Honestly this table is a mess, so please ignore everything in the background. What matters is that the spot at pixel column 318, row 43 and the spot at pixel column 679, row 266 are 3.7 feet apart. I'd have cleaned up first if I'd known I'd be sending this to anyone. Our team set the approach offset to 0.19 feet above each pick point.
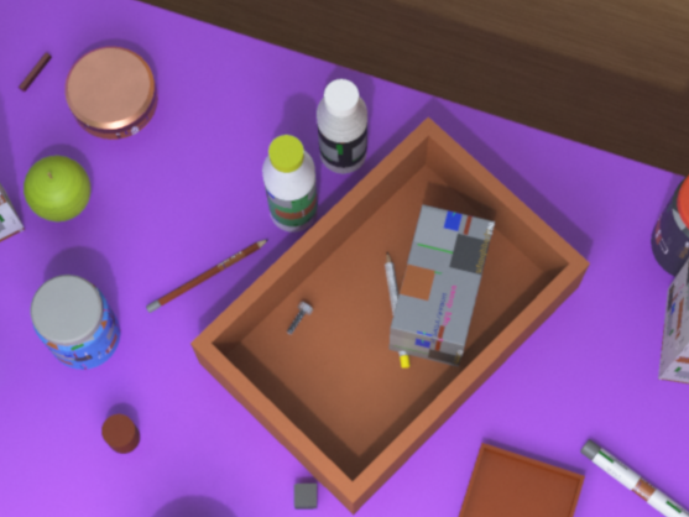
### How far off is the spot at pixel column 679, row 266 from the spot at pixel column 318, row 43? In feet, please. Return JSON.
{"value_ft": 3.7}

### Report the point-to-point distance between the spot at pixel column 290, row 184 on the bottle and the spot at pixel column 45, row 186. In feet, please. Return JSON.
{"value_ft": 1}

